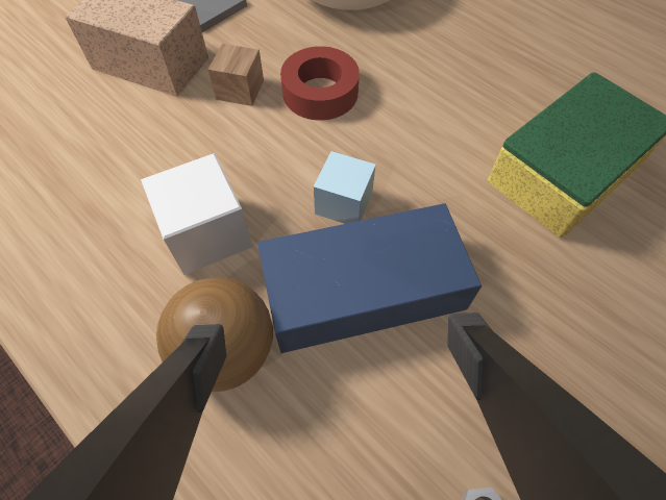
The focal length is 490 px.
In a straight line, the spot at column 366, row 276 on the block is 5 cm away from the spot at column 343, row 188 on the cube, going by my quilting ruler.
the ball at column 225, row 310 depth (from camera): 18 cm
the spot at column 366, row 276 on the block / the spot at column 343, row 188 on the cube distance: 5 cm
